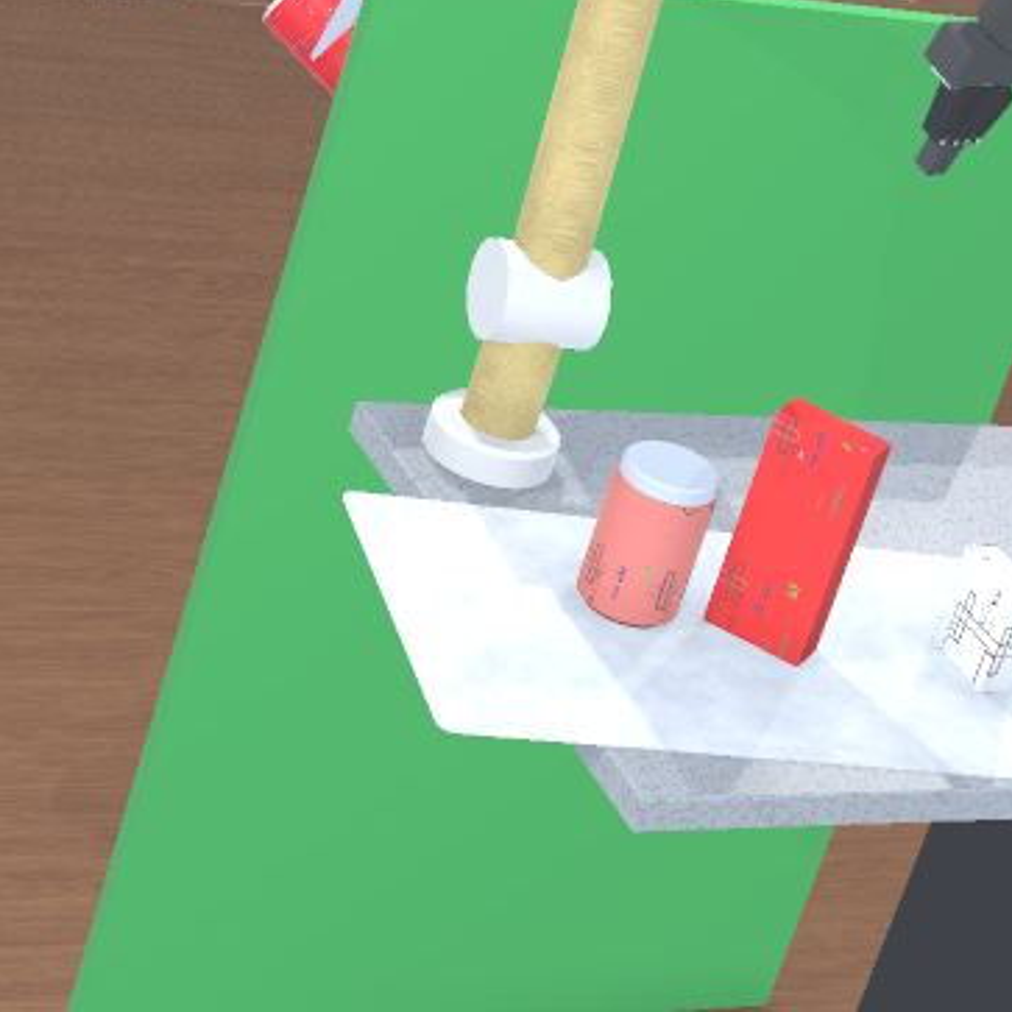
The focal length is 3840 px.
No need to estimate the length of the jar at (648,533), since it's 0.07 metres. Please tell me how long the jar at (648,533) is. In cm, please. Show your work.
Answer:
Actual size = 7.0 cm, as given
There's nothing to calculate: the length is 7.0 cm.
